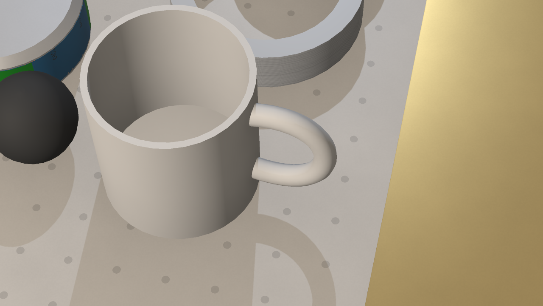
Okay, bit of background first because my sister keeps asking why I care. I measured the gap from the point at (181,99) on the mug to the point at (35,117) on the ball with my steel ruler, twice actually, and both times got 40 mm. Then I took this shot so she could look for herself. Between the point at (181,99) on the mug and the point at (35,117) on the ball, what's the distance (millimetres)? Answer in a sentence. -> The segment joining the point at (181,99) on the mug and the point at (35,117) on the ball has a length of 40 mm.
